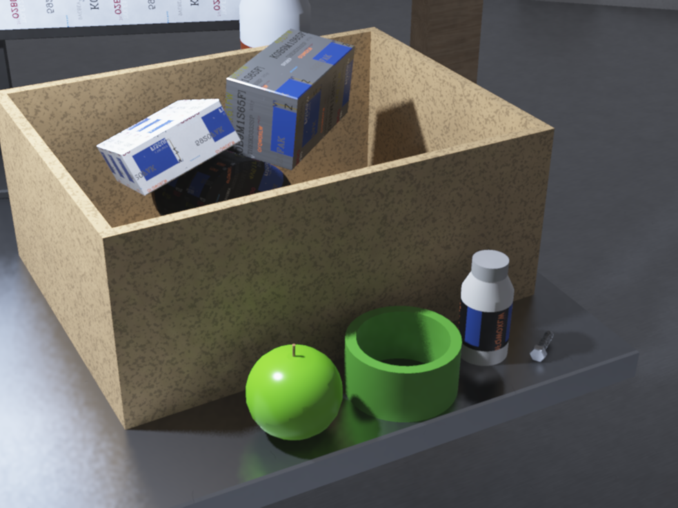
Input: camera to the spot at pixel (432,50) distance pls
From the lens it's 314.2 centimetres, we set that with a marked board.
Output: 314.2 centimetres
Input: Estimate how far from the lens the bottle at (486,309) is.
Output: Around 104.2 centimetres
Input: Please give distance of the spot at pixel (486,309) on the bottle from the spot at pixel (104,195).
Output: Around 49.3 centimetres
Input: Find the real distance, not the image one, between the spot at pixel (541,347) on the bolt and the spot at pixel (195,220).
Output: Around 38.8 centimetres
